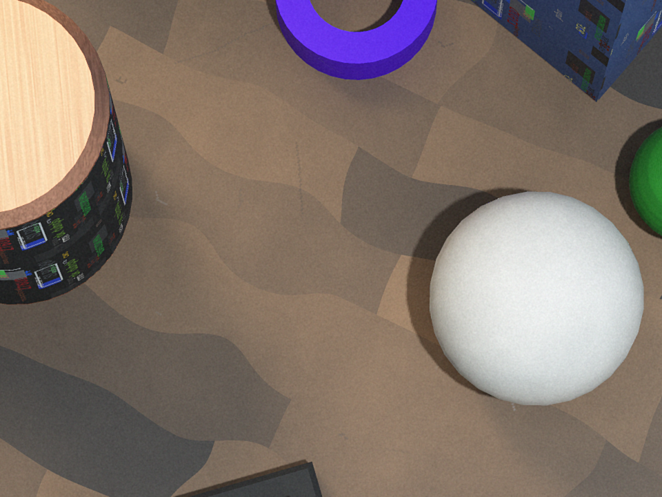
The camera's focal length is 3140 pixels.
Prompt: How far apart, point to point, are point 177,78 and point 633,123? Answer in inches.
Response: 5.9

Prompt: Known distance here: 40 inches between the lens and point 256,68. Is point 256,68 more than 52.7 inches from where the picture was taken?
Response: no

